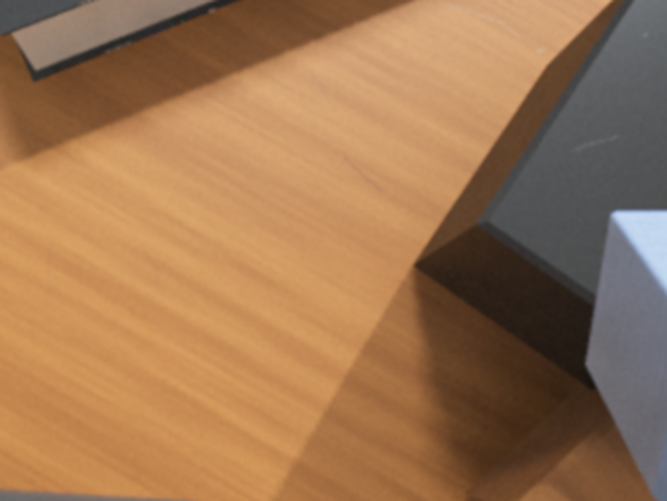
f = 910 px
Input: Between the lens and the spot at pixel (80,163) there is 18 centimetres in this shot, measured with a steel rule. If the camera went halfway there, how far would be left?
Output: 9 centimetres
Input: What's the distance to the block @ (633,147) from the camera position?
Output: 14 centimetres
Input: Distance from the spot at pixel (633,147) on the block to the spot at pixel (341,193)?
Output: 6 centimetres
